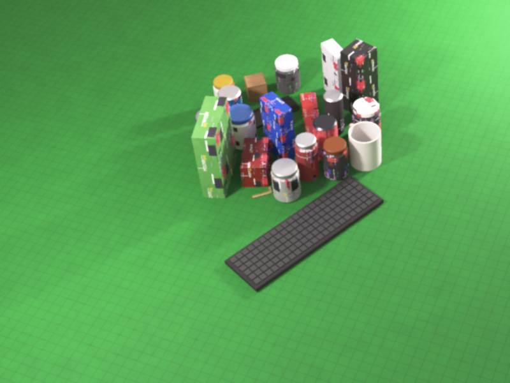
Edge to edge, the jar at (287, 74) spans 0.07 meters.
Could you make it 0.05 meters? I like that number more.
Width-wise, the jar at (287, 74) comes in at 0.07 meters.
